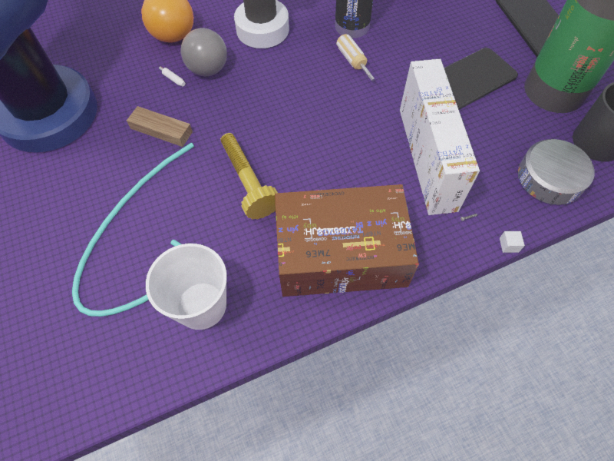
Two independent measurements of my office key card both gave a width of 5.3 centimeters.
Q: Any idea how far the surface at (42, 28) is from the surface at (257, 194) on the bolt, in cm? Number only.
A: 51.5
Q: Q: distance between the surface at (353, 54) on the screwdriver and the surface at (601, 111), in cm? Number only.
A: 34.2
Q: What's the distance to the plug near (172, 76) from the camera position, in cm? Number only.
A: 72.8
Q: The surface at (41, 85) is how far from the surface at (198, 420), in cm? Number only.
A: 103.2
